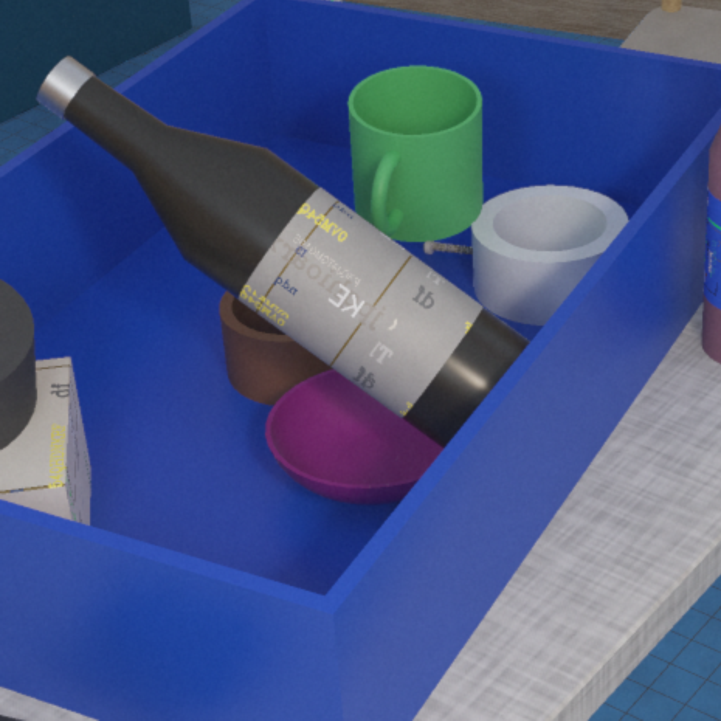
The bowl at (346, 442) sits 1.095 m from the camera.
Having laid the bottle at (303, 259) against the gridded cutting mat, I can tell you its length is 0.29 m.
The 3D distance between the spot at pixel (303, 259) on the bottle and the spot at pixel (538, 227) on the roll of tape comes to 0.326 m.
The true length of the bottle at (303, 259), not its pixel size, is 0.29 m.
